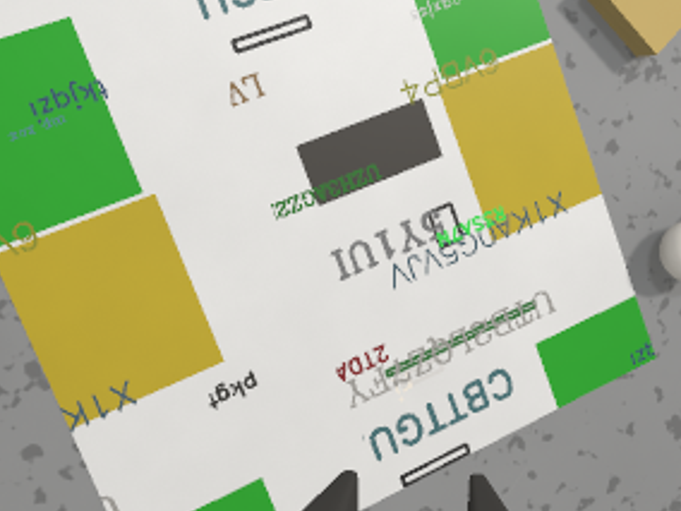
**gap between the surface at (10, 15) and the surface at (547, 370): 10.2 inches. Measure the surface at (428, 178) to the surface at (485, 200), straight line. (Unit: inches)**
I get 1.1 inches.

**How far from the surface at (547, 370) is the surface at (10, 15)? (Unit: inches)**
Based on your figure, 10.2 inches.

